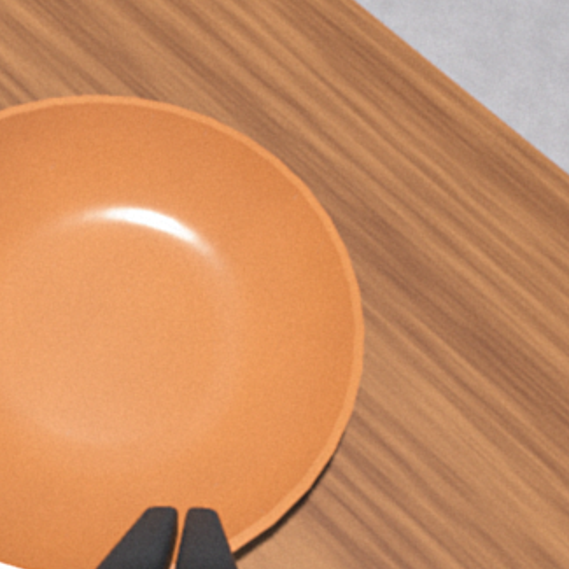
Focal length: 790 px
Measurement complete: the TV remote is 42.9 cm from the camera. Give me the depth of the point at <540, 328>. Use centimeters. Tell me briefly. 29.7 cm from the camera.
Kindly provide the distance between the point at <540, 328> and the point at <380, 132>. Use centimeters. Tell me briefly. Roughly 10.1 cm.
